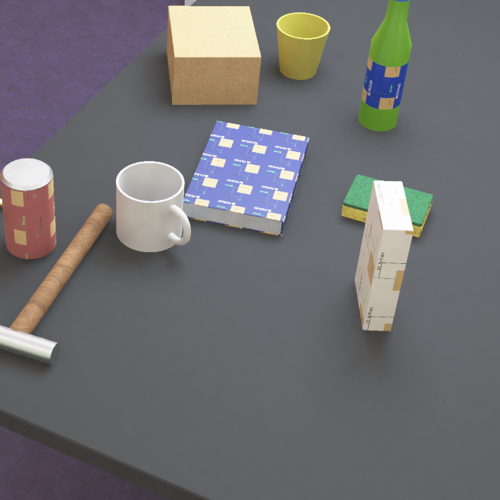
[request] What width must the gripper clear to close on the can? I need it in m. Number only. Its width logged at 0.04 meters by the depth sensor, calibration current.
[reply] 0.04
